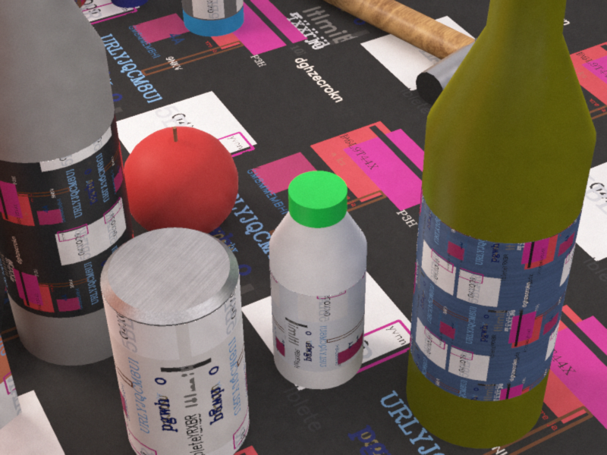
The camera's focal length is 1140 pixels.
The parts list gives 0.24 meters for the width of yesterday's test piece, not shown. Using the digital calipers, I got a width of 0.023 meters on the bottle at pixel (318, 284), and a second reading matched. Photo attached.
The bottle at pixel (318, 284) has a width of 0.023 meters.
